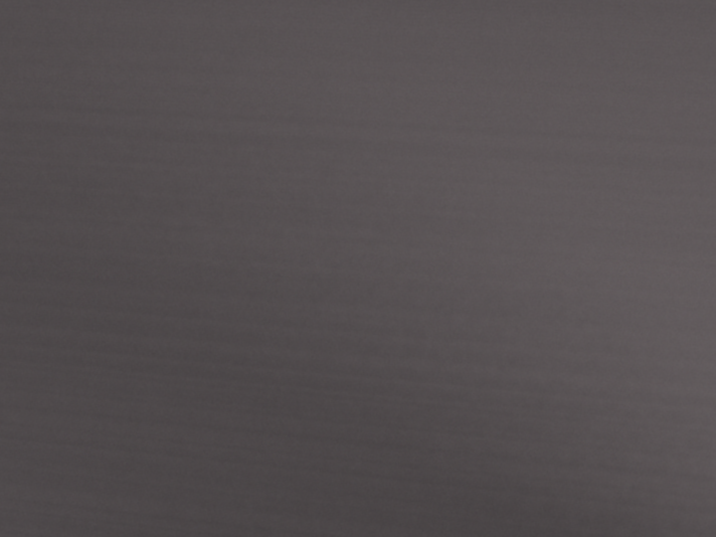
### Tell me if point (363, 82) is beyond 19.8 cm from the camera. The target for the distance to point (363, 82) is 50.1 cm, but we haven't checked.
no

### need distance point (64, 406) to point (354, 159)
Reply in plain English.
~8.6 cm

